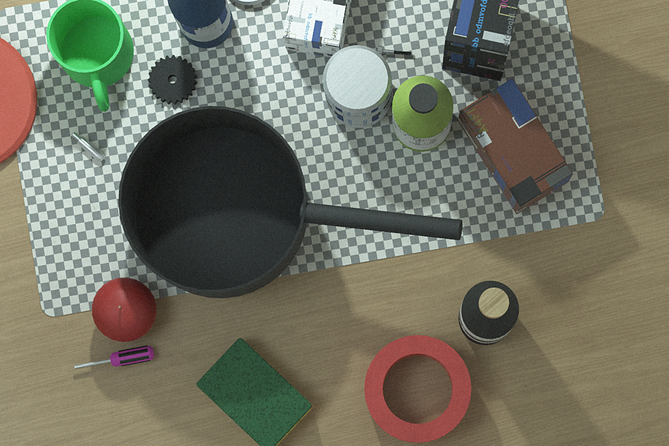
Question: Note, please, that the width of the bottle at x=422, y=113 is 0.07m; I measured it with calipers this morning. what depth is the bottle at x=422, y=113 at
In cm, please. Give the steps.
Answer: Real size = 7.0 cm (from the question)
Opposite edges: (392, 113), (452, 113)
Size in pixels = 452 - 392 = 60 px
Focal length ≈ 2260 px
Depth = focal length · real size / size in pixels = 2260 · 7.0 / 60 = 263.7 cm
